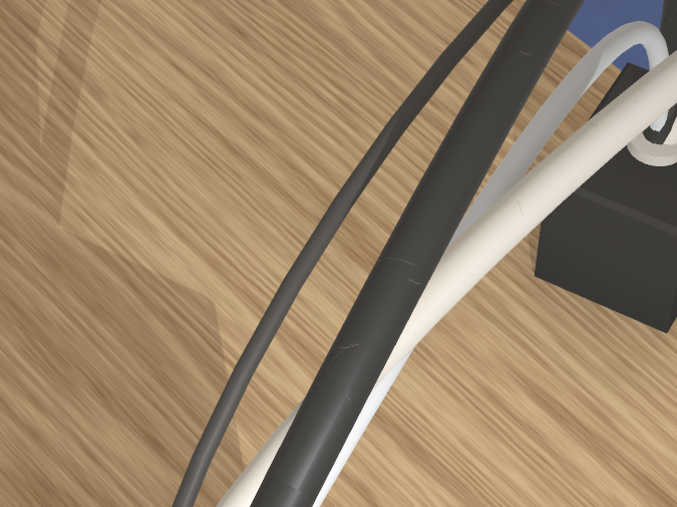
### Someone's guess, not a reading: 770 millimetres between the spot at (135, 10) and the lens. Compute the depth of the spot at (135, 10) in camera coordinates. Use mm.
around 904 millimetres

